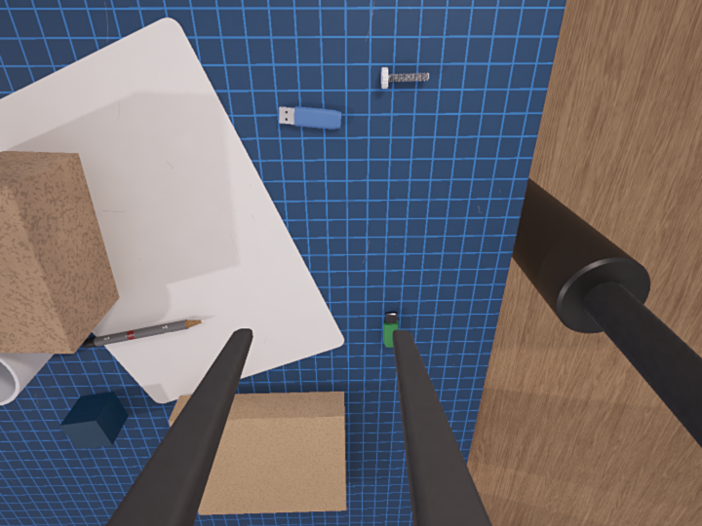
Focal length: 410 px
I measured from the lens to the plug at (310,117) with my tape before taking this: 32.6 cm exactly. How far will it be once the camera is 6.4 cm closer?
26.2 cm
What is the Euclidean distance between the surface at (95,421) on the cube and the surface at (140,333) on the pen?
roughly 11.4 cm
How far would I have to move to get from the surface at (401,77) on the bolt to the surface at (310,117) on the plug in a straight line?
roughly 7.5 cm
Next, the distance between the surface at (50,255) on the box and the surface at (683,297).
roughly 178 cm
